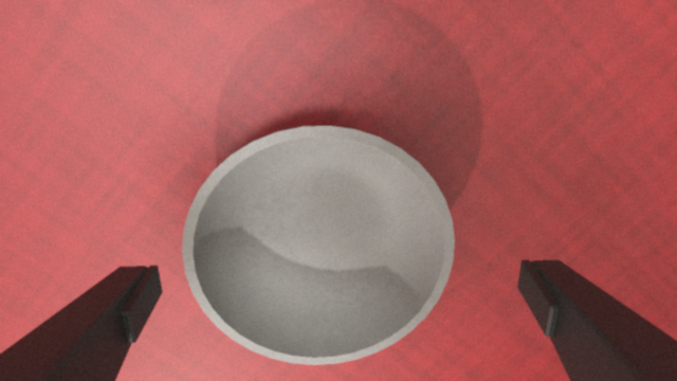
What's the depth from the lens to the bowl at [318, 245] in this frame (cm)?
16.7 cm

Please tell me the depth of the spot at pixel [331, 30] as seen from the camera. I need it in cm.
14.6 cm

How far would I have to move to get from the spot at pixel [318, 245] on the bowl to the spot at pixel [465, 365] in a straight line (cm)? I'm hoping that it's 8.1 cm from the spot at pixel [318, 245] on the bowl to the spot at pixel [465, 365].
7.9 cm

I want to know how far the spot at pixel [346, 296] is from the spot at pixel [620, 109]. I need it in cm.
10.7 cm

